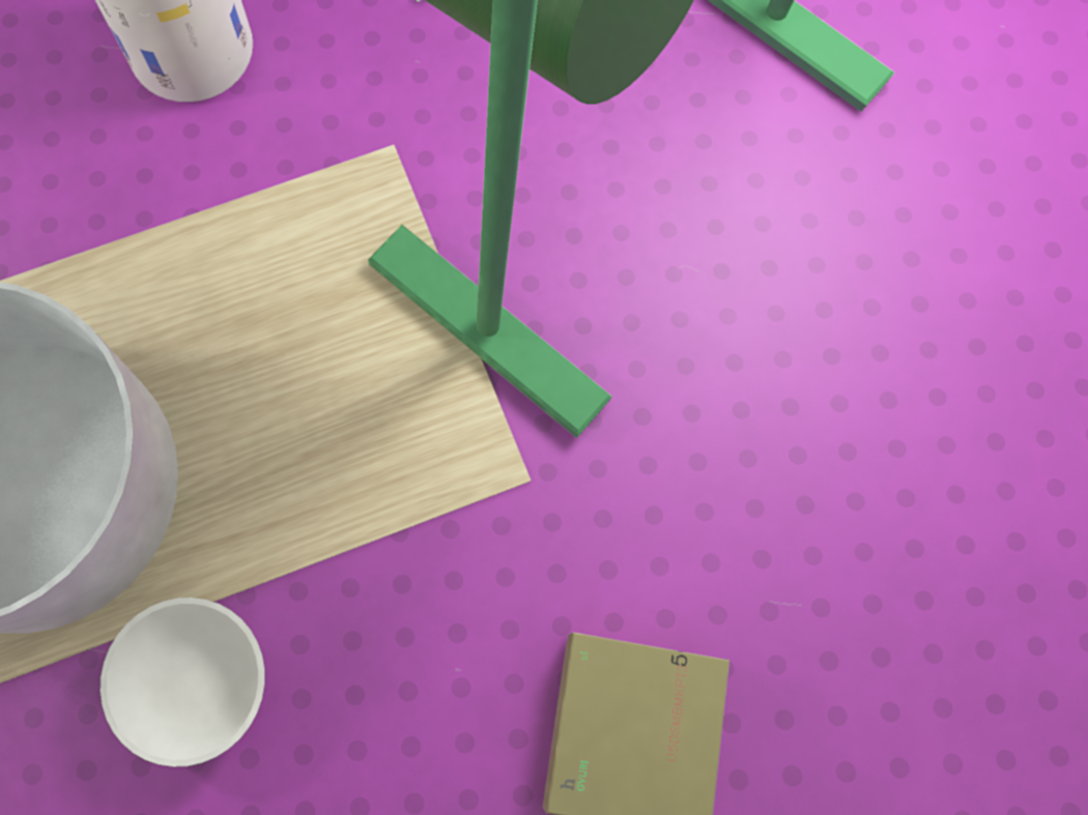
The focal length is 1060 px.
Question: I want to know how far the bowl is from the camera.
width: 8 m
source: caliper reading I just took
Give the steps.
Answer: 8 m can't be right, so I'll go by the picture.
Actual size ≈ 8.3 cm
Edges: (102, 681), (263, 681)
Size in pixels = 263 − 102 = 161 px
Depth = focal length × actual size ÷ size in pixels = 1060 × 8.3 ÷ 161 = 54.6 cm
